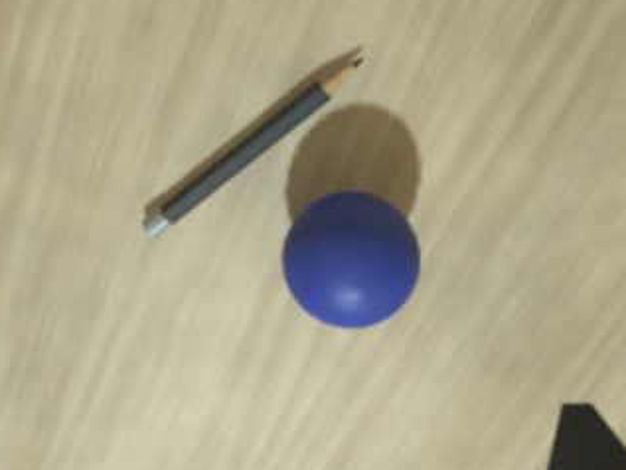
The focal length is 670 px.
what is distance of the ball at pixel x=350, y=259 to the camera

About 9.9 inches.

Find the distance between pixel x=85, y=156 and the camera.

About 11.1 inches.

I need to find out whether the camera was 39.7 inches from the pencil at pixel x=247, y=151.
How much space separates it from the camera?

About 10.9 inches.

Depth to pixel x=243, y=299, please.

About 12.4 inches.

